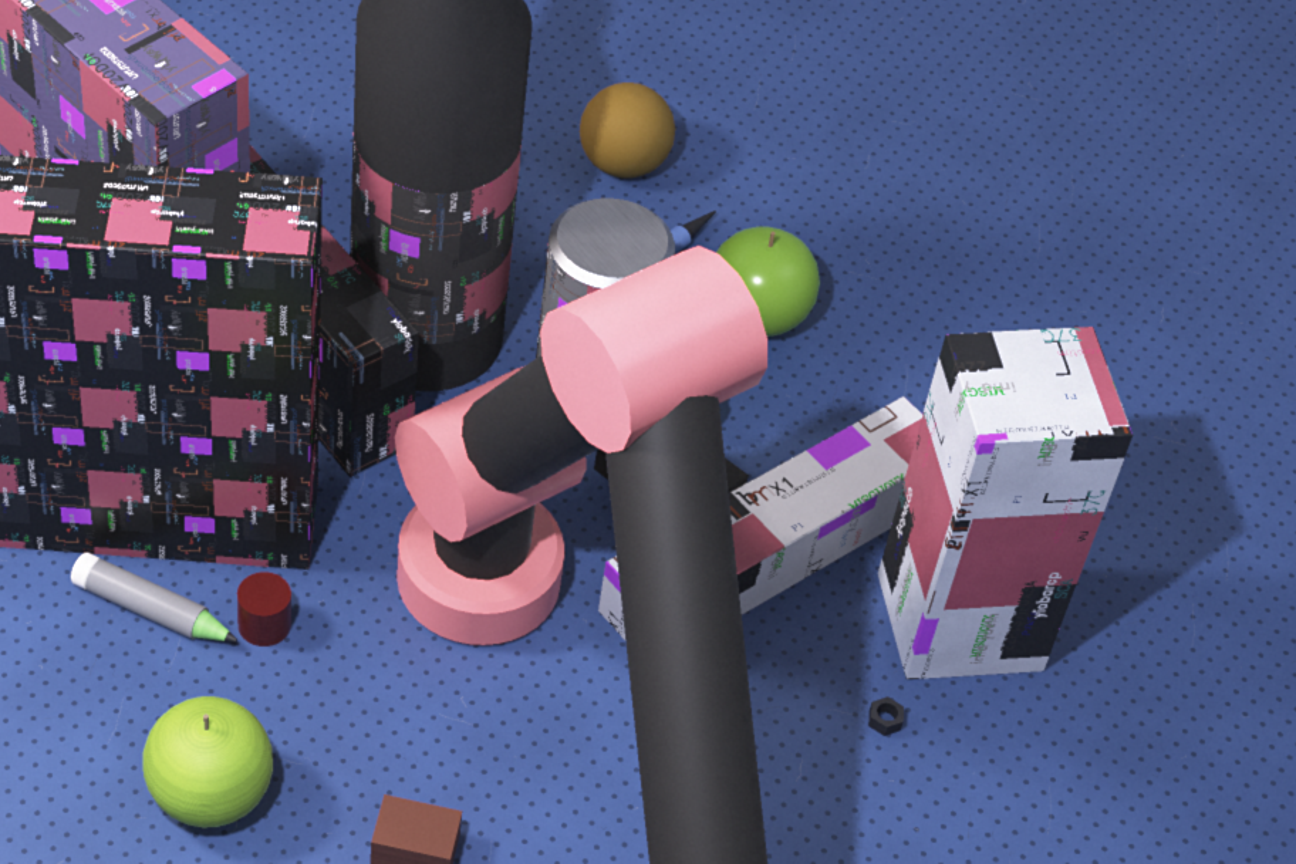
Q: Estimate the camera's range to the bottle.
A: about 1.3 m
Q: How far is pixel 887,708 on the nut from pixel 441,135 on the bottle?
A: about 0.36 m
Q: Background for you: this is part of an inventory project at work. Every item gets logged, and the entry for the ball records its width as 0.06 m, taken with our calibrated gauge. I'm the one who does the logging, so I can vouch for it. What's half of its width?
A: 0.03 m
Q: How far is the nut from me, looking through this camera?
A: about 1.42 m
